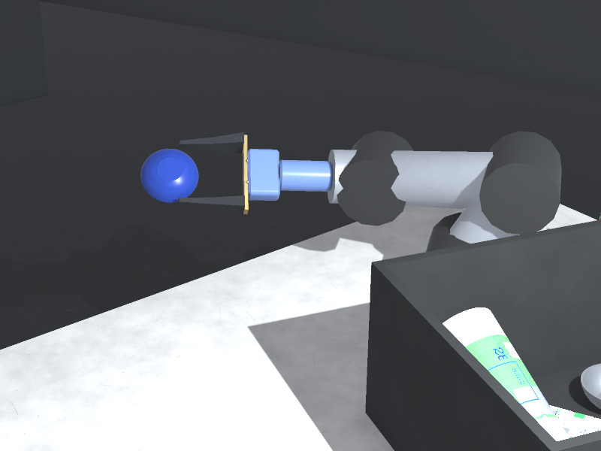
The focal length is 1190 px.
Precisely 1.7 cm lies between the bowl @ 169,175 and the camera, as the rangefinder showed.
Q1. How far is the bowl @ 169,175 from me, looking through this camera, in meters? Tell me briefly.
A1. It looks closer to 1.7 m, so I'd double-check that 1.7 cm.

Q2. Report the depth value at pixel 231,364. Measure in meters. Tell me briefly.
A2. I'd say 1.6 m.

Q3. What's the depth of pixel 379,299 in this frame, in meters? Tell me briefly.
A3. 1.4 m from the camera.

